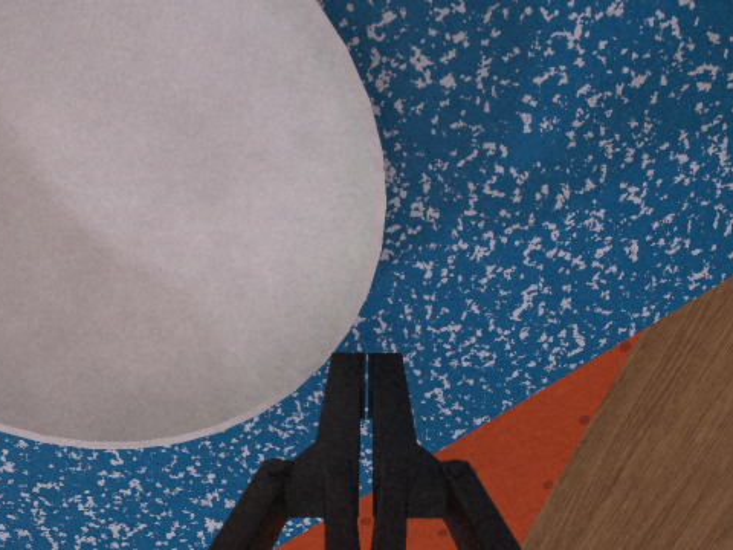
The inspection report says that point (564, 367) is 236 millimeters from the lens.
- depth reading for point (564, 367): 236 millimeters
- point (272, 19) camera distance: 148 millimeters
